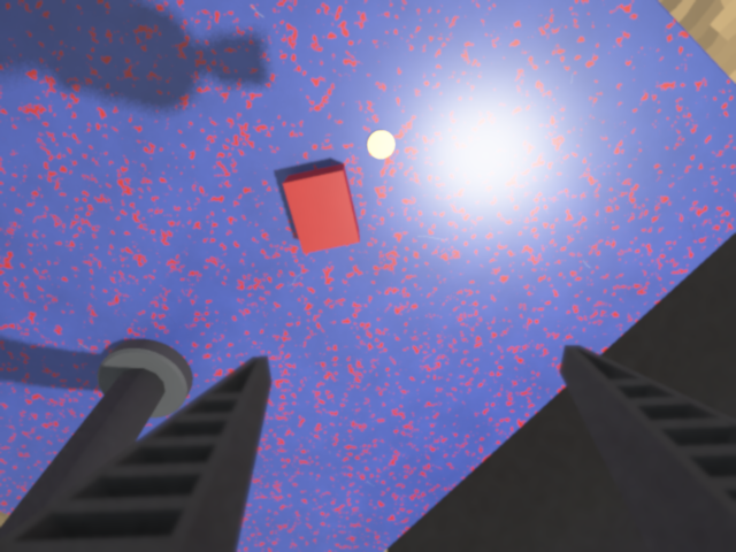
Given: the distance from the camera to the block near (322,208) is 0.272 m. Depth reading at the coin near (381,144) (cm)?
The depth is 27.8 cm.
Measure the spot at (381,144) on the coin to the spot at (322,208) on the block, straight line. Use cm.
I get 5.7 cm.
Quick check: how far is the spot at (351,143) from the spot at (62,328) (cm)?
It comes to 26.4 cm.
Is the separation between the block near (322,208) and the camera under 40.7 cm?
yes
